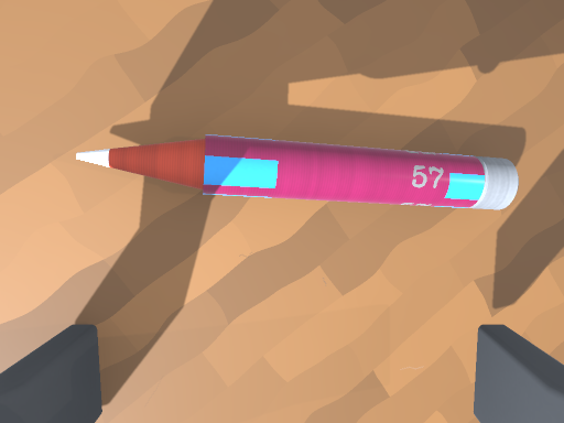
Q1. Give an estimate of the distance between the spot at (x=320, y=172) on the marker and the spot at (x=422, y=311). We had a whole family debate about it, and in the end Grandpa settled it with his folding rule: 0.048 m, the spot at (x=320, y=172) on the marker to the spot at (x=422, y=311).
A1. 0.048 m

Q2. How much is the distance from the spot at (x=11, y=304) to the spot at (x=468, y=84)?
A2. 0.114 m

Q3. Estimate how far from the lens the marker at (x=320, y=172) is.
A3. 0.085 m

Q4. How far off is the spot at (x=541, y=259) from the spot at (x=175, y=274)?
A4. 0.094 m

